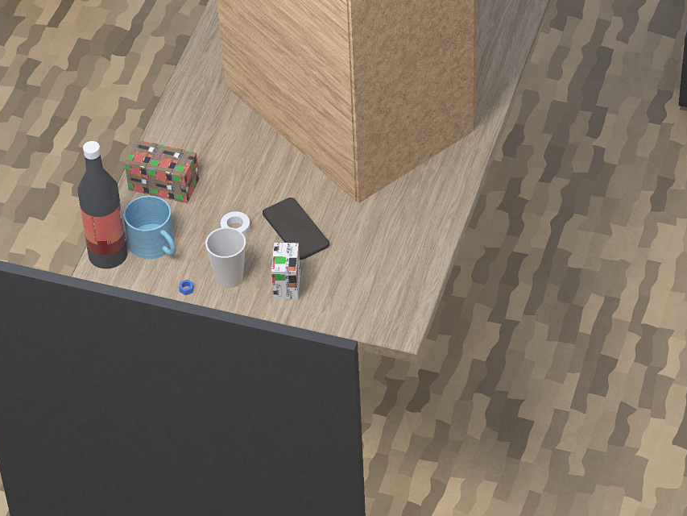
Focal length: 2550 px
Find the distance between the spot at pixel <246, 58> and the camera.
about 5.07 m
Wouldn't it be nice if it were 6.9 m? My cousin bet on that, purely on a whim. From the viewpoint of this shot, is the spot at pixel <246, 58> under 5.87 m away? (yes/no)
yes
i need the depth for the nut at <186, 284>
about 4.87 m
